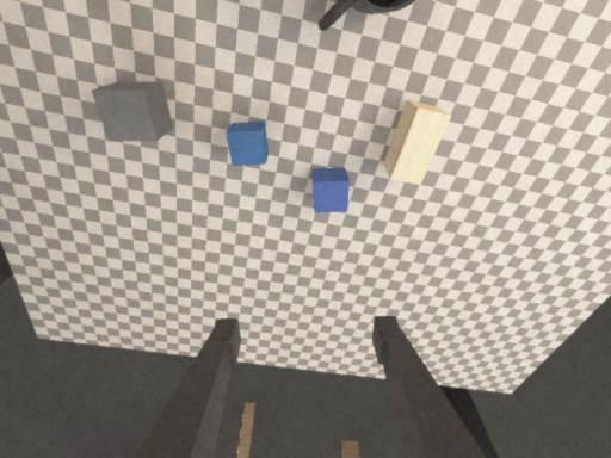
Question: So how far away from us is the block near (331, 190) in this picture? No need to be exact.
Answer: 39 centimeters

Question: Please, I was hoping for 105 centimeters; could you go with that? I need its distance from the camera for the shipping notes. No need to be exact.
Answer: 39 centimeters

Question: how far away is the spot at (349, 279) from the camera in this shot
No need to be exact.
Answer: 52 centimeters

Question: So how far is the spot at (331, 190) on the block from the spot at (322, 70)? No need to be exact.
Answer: 13 centimeters

